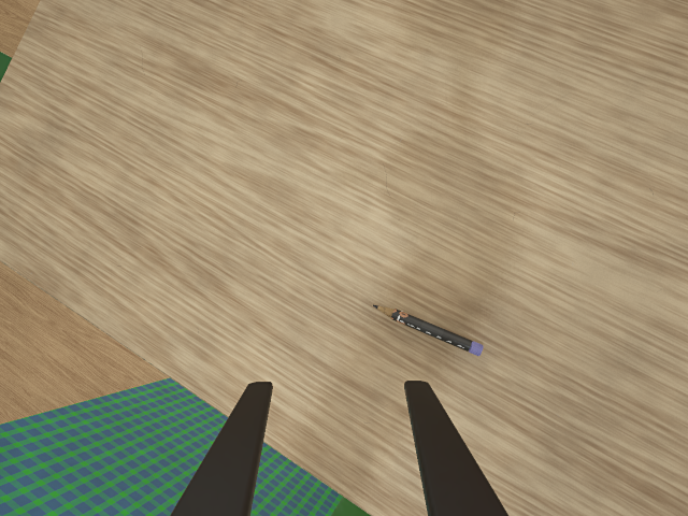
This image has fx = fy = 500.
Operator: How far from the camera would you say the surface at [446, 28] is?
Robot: 43.1 cm
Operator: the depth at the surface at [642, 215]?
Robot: 38.4 cm
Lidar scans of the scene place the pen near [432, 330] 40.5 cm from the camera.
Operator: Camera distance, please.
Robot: 40.5 cm
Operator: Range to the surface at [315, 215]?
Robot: 44.7 cm
